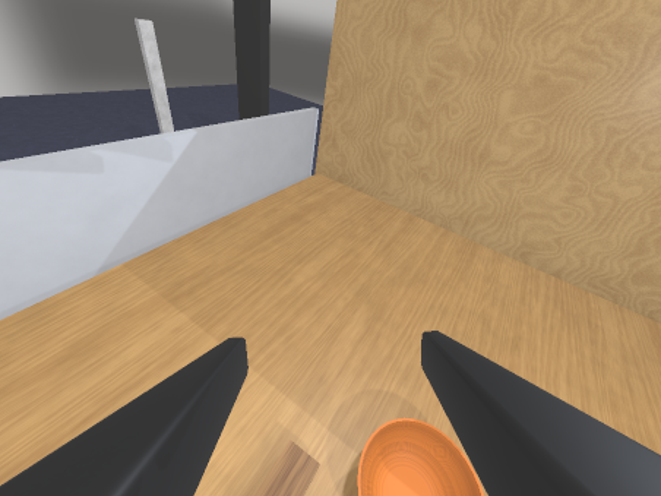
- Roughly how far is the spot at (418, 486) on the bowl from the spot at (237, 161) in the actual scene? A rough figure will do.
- Approximately 0.72 meters
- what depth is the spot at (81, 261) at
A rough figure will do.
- Approximately 0.5 meters
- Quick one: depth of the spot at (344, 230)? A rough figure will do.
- Approximately 0.73 meters
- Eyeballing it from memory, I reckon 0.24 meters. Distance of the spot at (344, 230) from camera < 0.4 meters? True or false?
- False
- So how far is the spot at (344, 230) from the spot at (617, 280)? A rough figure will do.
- Approximately 0.66 meters
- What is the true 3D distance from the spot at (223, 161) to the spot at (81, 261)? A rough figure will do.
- Approximately 0.35 meters
